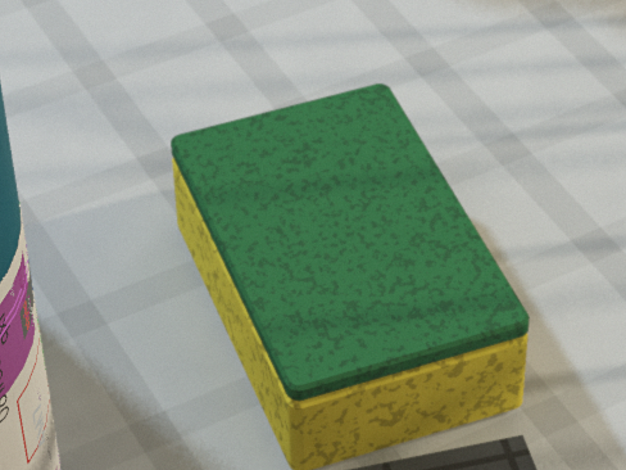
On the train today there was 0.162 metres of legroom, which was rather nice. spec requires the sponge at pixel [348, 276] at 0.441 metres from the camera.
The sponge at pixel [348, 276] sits 0.57 metres from the camera.
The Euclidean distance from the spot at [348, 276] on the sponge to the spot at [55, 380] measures 0.09 metres.
